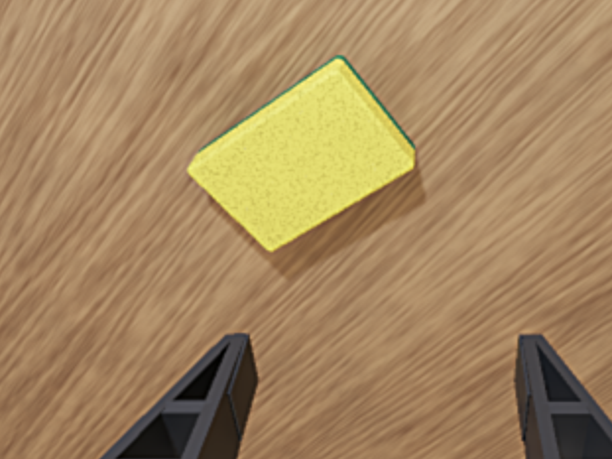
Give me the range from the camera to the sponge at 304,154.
37.5 cm
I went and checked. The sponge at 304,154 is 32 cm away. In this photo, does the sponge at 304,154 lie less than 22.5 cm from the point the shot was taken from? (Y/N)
N
